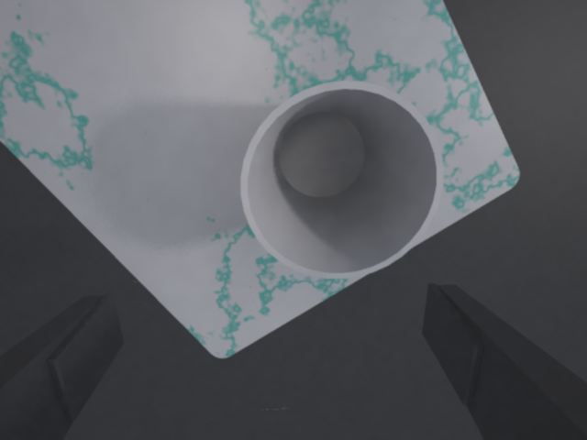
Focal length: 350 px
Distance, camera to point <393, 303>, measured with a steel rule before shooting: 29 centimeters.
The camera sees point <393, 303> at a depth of 29 centimeters.
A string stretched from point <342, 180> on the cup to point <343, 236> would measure 6 centimeters.
